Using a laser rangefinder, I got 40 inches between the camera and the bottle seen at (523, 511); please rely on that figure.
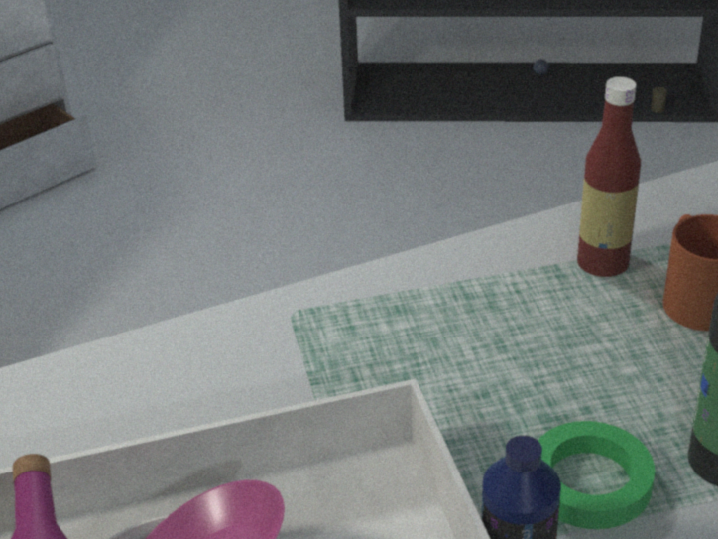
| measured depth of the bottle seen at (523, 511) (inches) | 40 |
